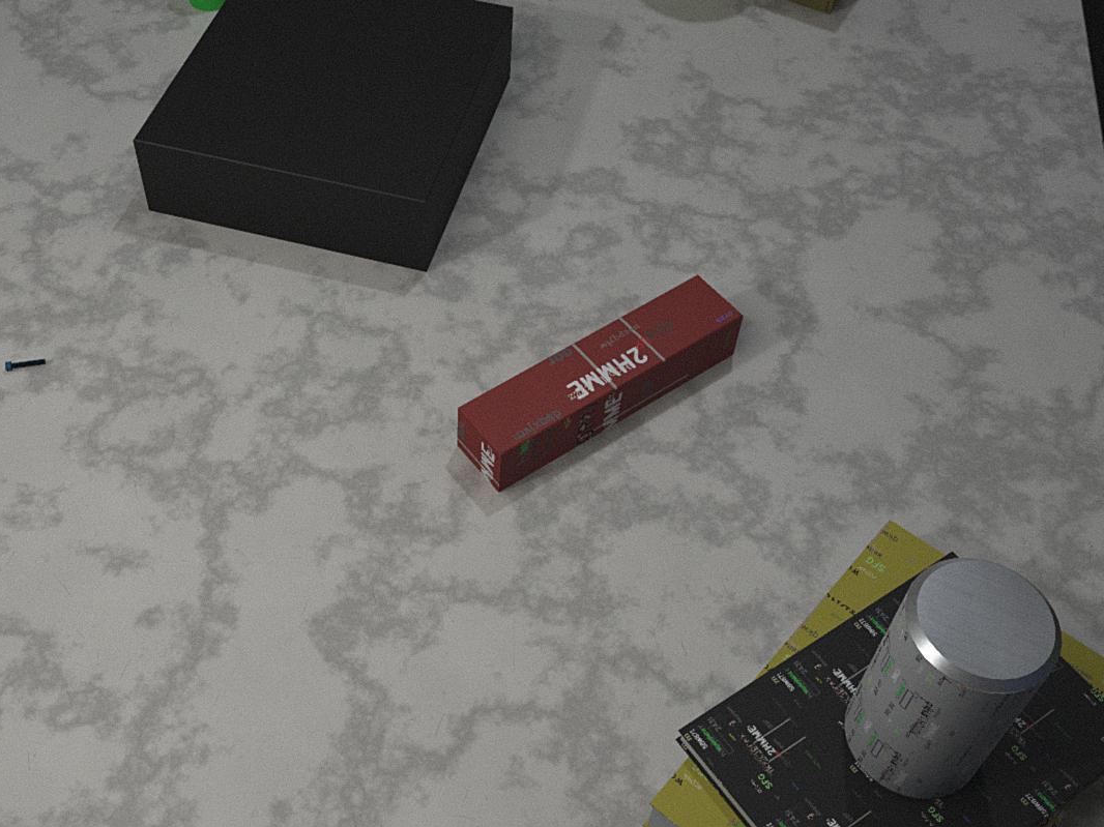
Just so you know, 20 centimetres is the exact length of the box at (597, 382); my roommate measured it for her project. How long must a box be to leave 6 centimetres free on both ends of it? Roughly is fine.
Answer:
32 centimetres
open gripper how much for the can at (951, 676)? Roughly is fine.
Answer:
Approx. 7 centimetres
